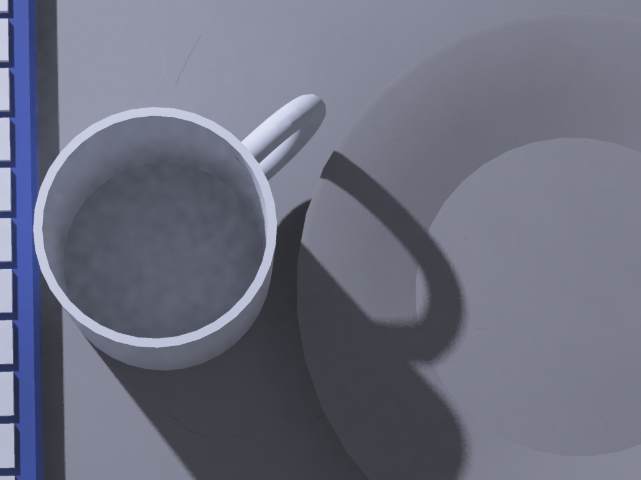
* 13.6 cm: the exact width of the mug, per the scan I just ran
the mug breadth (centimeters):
13.6
